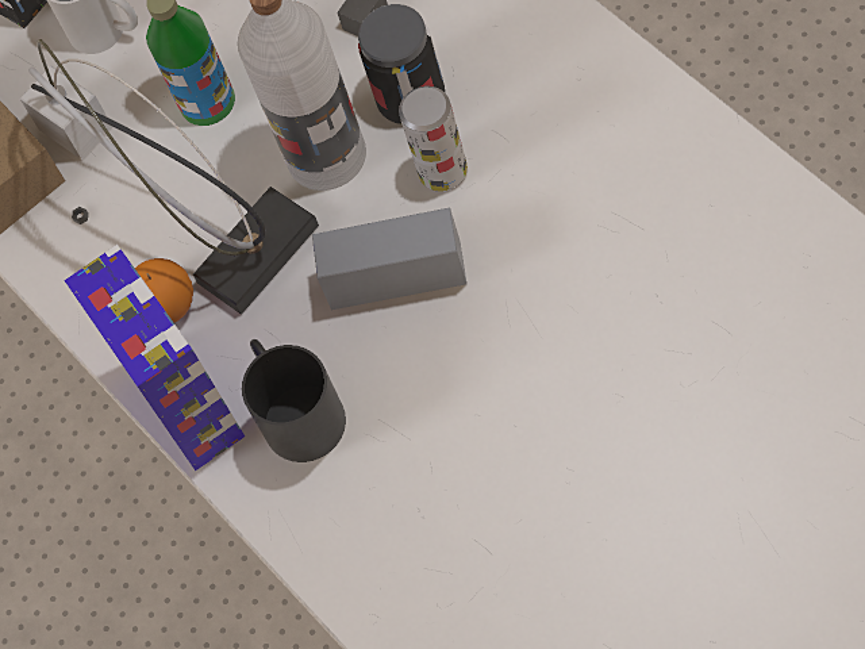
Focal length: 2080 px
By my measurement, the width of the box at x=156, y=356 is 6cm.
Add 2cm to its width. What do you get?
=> 8cm
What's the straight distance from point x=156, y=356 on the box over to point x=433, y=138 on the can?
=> roughly 38cm
